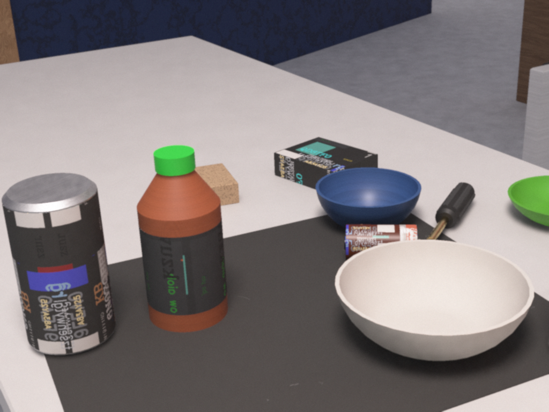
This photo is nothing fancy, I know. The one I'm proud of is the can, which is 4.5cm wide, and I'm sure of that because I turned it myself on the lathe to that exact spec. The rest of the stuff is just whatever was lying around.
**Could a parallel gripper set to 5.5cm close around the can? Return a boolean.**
true

